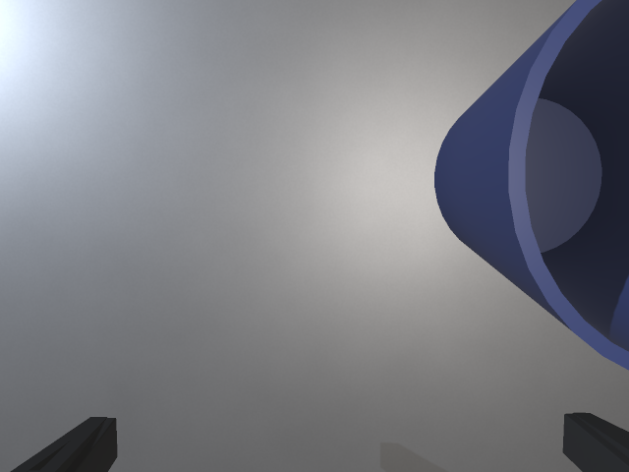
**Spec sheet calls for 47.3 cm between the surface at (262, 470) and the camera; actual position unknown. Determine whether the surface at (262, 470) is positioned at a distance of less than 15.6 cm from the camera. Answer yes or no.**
no

